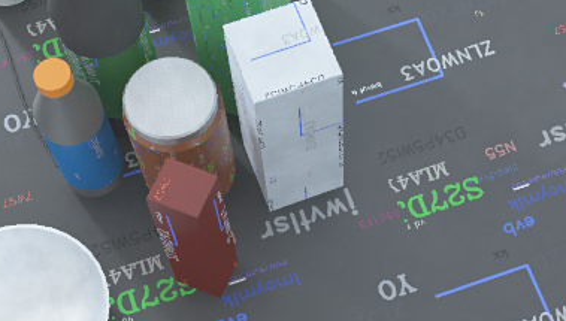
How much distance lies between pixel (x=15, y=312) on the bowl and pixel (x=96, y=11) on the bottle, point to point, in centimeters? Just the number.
29.4
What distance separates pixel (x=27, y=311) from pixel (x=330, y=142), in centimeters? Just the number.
31.5
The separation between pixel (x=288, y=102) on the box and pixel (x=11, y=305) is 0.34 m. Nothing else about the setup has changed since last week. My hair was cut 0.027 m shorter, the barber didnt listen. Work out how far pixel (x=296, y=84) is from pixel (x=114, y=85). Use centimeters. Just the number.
21.2
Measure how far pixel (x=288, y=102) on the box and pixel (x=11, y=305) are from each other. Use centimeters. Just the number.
34
